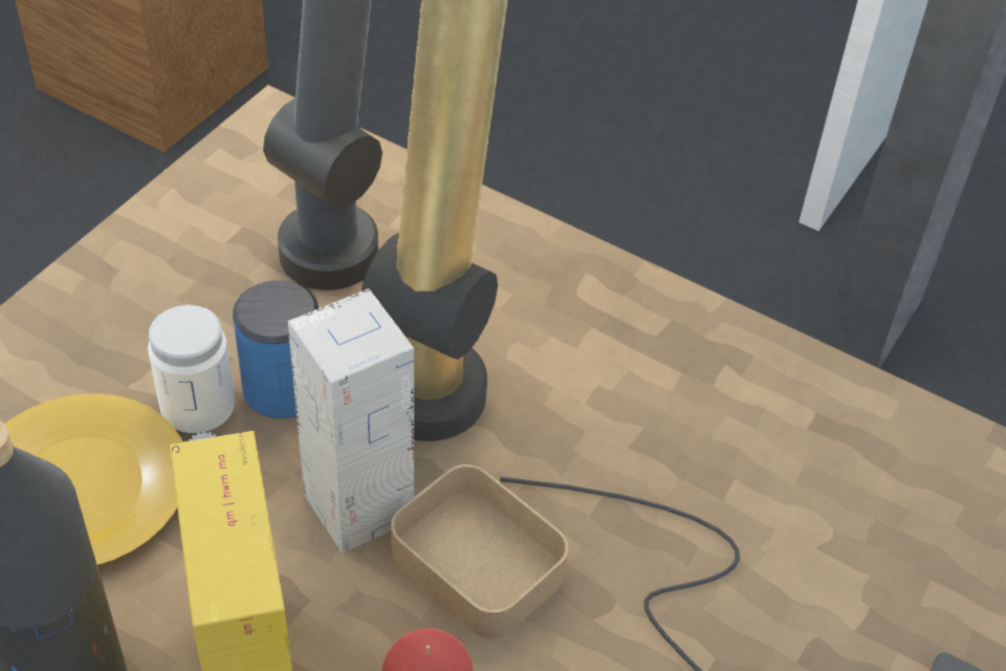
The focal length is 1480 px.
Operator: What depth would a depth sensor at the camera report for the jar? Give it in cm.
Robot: 125.5cm
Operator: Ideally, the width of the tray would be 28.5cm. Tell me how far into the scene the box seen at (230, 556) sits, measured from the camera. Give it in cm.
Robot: 98.5cm
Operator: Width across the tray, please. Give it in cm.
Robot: 13.9cm
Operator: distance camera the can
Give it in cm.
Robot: 125.6cm
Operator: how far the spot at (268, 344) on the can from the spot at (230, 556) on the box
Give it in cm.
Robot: 30.5cm
